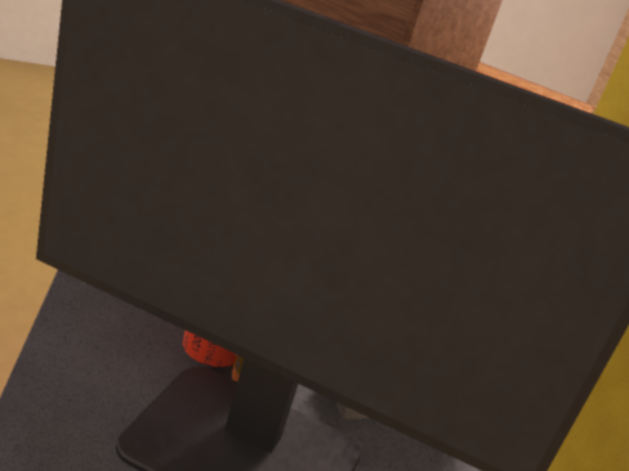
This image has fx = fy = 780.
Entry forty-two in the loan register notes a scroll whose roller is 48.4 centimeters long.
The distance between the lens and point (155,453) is 76.1 centimeters.
